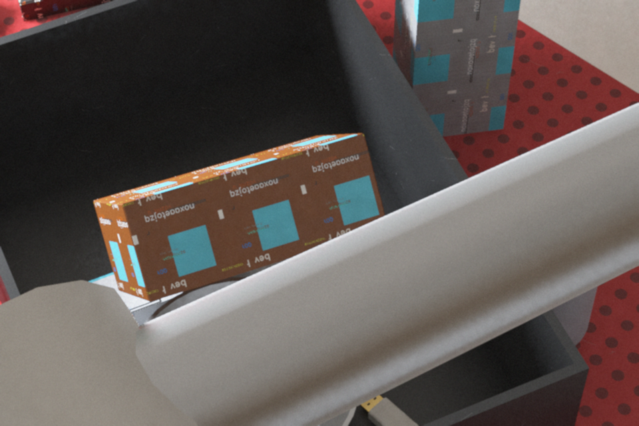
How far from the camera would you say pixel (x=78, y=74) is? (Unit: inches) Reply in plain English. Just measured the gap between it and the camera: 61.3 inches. The distance between the lens and pixel (x=78, y=74) is 61.3 inches.
